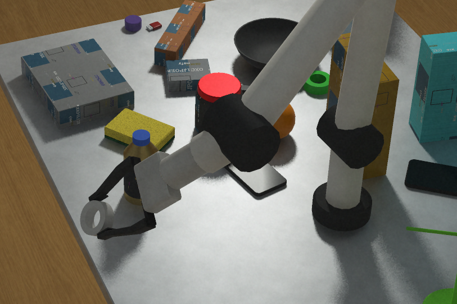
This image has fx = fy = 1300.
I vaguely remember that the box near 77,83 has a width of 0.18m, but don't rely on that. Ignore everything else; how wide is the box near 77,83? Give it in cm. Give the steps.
Distance from the camera: about 249.0 cm
Opposite edges: (35, 94), (118, 71)
Size in the image = sqrt((118 - 35)^2 + (94 - 71)^2) = 86 px
Actual size = distance from the camera * size in the image / focal length = 249.0 * 86 / 1300 = 16.5 cm
